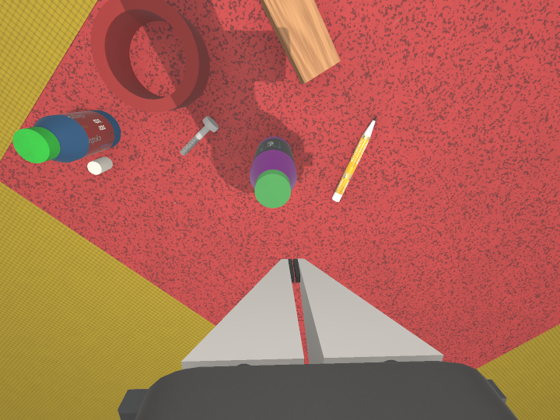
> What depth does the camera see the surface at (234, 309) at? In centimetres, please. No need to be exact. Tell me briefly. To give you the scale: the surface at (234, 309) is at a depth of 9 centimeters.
The depth is 9 centimeters.
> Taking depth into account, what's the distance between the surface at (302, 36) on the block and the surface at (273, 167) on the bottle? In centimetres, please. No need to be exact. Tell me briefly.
It comes to 13 centimeters.
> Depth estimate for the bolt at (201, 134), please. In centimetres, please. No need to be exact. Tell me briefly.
It's 32 centimeters away.
